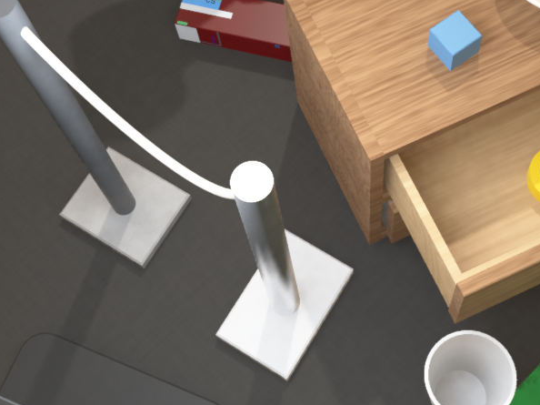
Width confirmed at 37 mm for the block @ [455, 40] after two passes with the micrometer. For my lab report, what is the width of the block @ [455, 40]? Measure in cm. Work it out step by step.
Physical size = 3.7 cm (given)
Answer: 3.7 cm
